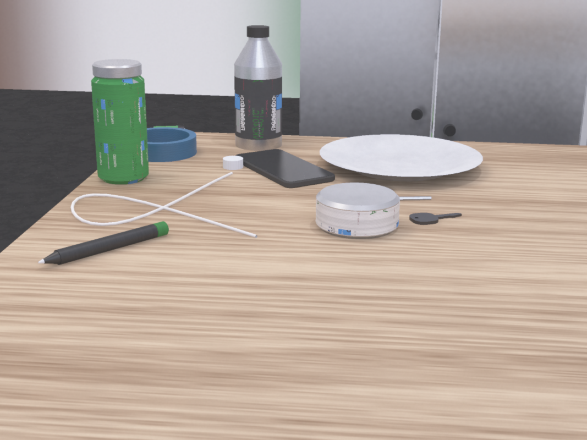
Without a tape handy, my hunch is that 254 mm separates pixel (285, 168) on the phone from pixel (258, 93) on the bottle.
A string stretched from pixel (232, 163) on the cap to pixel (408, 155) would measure 235 mm.
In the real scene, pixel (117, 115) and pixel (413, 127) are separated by 1178 mm, point to point.
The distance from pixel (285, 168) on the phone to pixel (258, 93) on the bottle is 140 mm.
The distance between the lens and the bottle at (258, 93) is 1146 mm.
